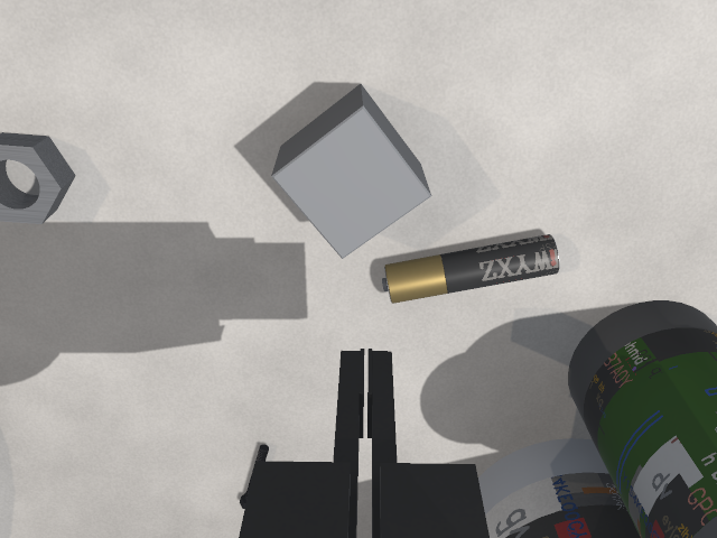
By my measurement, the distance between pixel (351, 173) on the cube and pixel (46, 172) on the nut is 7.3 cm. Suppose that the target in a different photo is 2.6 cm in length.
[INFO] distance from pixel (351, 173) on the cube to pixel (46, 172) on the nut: 7.3 cm.
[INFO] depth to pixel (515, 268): 17.4 cm.
